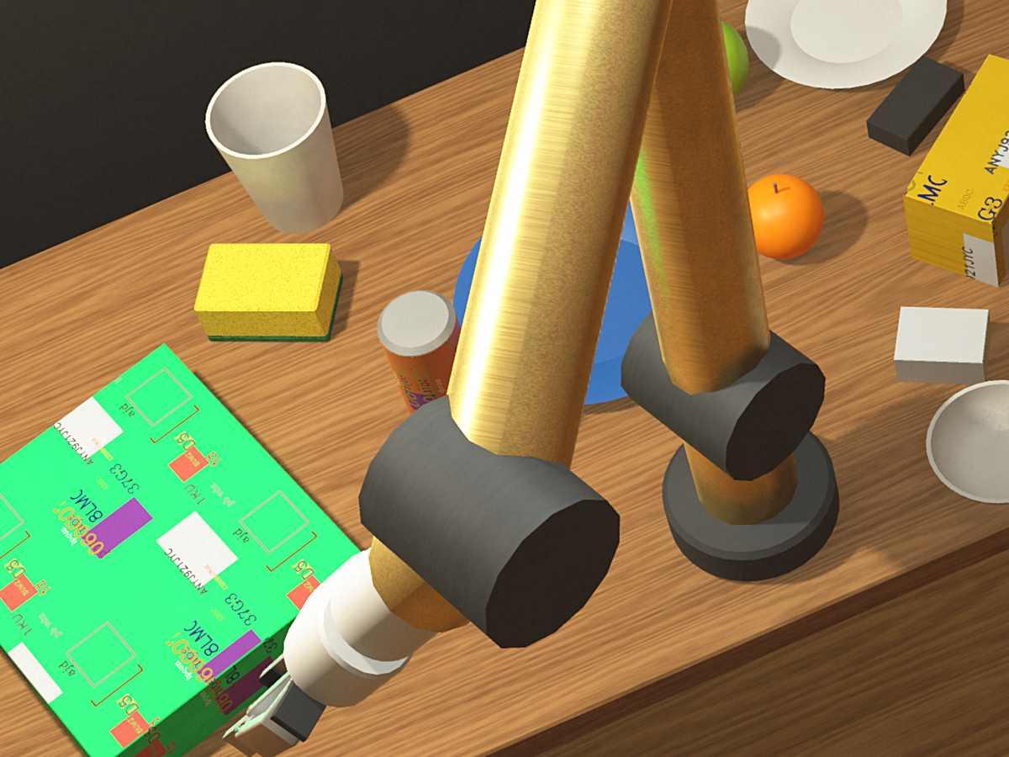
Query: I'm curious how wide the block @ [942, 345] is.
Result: 0.06 m
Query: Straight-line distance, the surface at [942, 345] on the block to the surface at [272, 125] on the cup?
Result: 0.53 m
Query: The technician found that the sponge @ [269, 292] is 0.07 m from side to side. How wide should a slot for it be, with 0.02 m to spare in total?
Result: 0.09 m
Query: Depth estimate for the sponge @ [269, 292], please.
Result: 2.07 m
